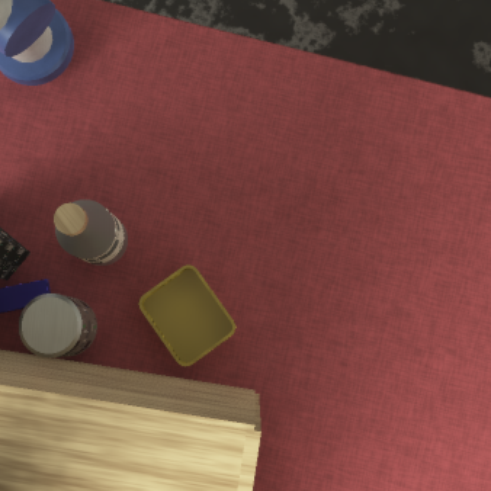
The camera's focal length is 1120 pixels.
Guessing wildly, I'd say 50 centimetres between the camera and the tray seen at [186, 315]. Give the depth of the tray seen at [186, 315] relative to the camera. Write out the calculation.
Actual size ≈ 7.9 cm
Edges: (158, 336), (215, 295)
Size in pixels = √((215 - 158)² + (336 - 295)²) = 70 px
Depth = focal length · actual size / size in pixels = 1120 · 7.9 / 70 = 126.4 cm
